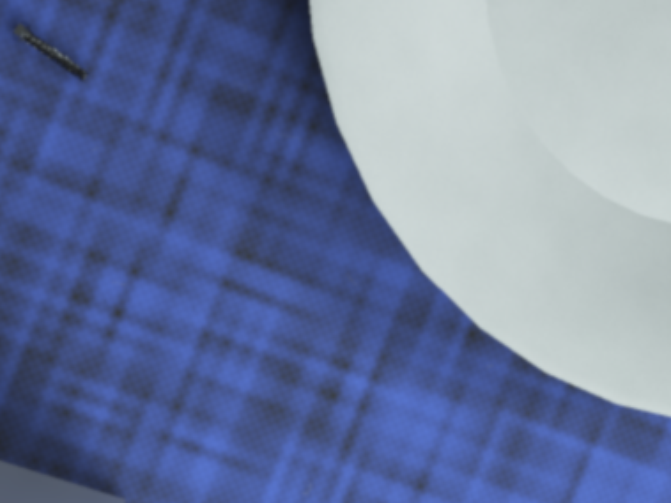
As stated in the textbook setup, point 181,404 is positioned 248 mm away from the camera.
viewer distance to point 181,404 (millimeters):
248
